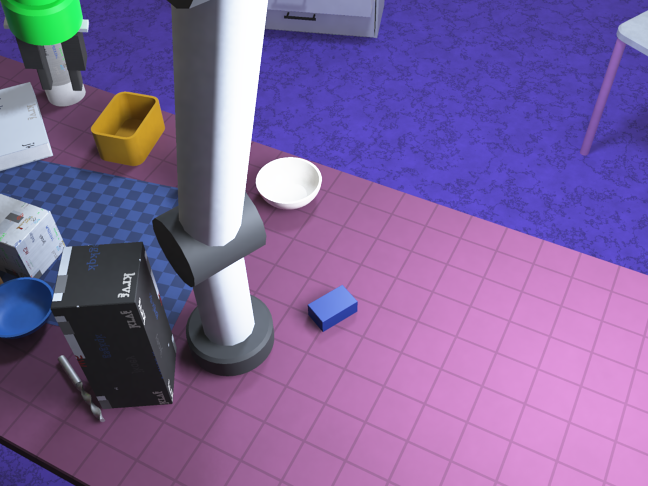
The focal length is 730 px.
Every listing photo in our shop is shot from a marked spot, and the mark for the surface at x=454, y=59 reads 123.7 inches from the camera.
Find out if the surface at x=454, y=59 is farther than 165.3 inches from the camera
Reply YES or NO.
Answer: NO
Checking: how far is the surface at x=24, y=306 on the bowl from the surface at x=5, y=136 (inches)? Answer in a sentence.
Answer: I get 14.3 inches.
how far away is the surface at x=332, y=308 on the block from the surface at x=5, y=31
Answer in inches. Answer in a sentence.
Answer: It comes to 116.8 inches.
